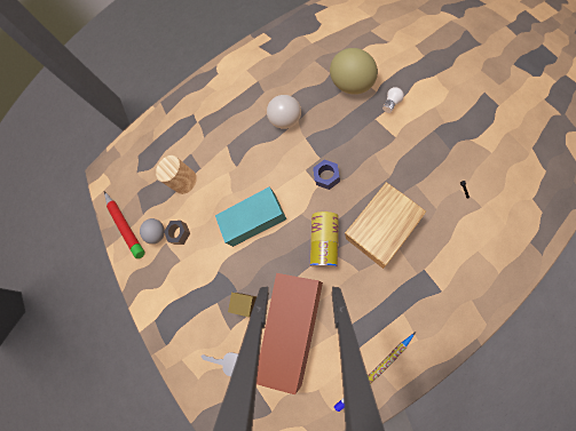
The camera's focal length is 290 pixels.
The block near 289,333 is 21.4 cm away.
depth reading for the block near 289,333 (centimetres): 21.4
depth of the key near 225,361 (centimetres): 24.1
